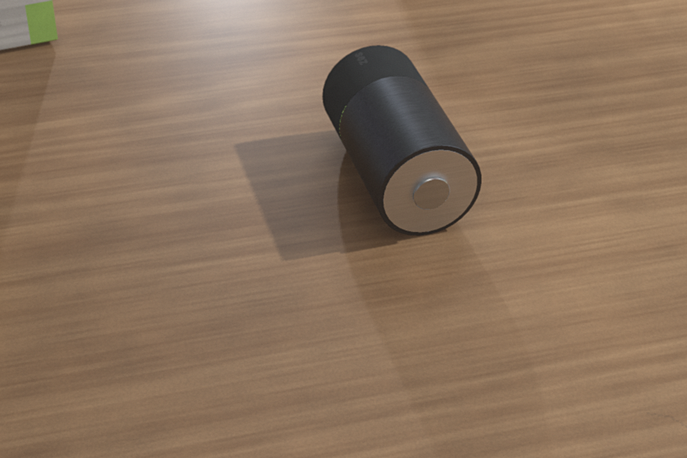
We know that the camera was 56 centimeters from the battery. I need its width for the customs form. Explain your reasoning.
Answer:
Depth: about 56.0 cm (given)
Opposite edges: (355, 166), (444, 113)
Apparent size = sqrt((444 - 355)^2 + (166 - 113)^2) = 104 px
Focal length: about 1410 px
Physical size = depth * apparent size / focal length = 56.0 * 104 / 1410 = 4.1 cm
